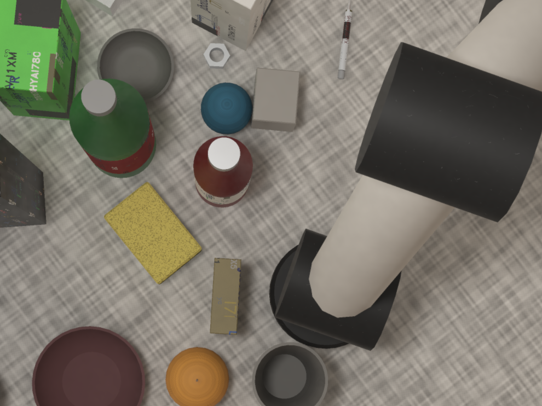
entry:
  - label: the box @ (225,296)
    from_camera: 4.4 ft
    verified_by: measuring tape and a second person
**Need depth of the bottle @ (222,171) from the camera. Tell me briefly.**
That's 4 ft.

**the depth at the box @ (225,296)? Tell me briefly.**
The depth is 4.4 ft.

